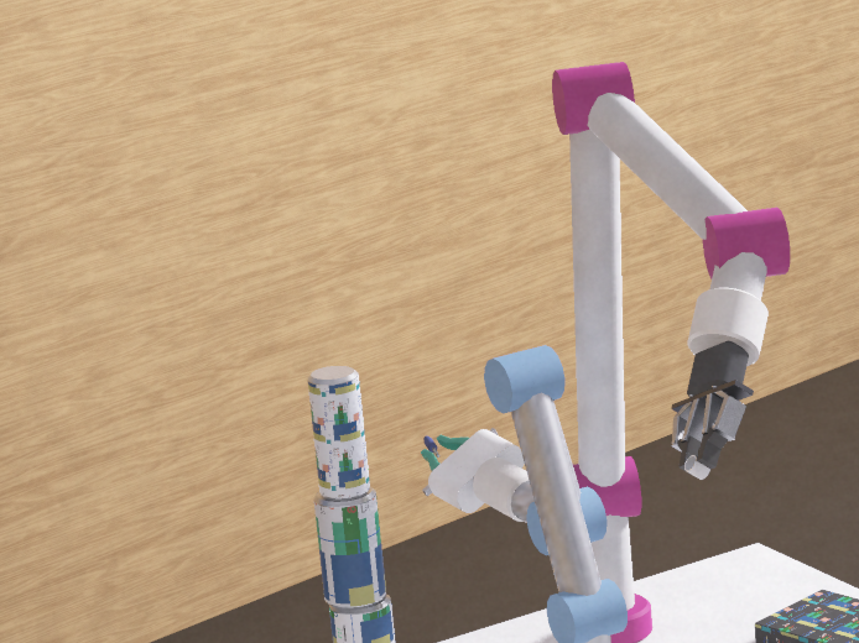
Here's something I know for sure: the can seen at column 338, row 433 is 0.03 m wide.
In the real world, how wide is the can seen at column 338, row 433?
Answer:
0.03 m
